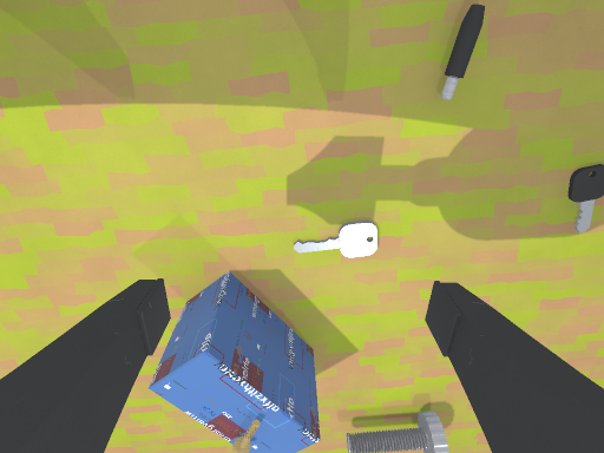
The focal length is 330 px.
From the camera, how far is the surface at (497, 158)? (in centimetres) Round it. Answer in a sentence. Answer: The range from the camera to the surface at (497, 158) is 19 centimeters.
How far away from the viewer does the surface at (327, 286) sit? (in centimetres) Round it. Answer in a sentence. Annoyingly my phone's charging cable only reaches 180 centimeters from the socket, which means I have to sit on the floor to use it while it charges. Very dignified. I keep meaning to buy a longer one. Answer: Seen from the camera, the surface at (327, 286) lies at a depth of 22 centimeters.
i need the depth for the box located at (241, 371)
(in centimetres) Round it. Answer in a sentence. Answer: The camera is separated from the box located at (241, 371) by 17 centimeters.
